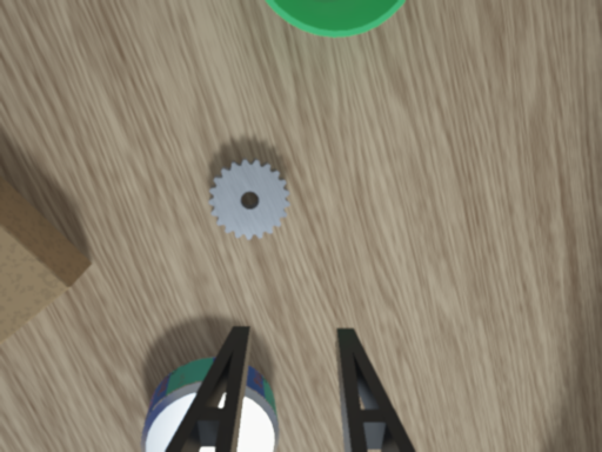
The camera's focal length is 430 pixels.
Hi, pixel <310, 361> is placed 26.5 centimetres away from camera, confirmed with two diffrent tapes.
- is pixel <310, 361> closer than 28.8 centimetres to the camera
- Yep
